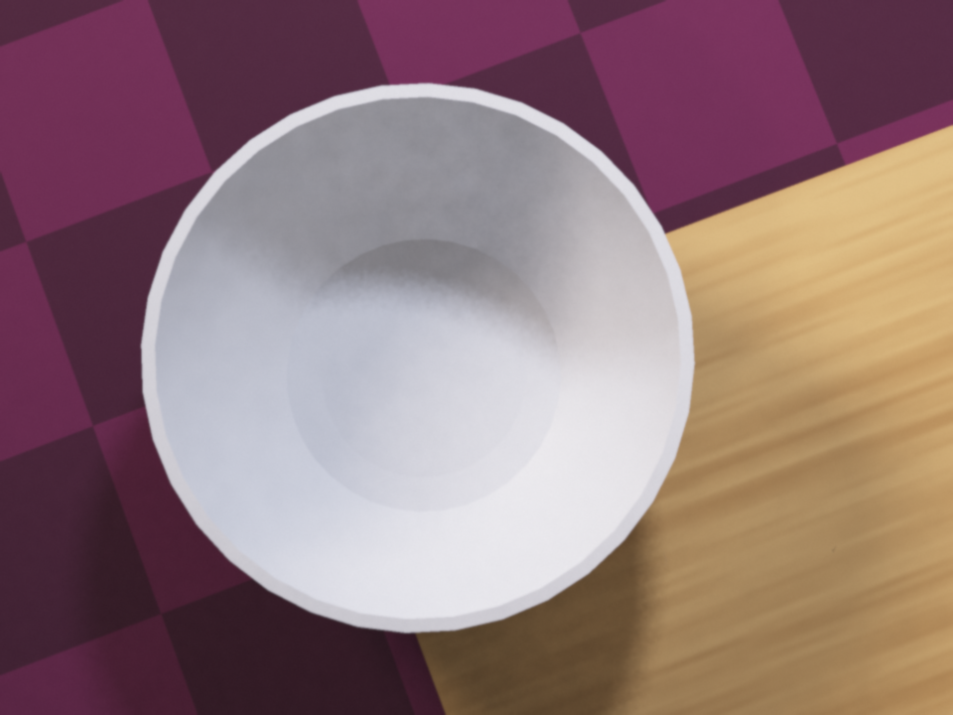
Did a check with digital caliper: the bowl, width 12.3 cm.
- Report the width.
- Width-wise, the bowl comes in at 12.3 cm.
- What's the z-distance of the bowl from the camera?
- The camera sees the bowl at a depth of 58.8 cm.
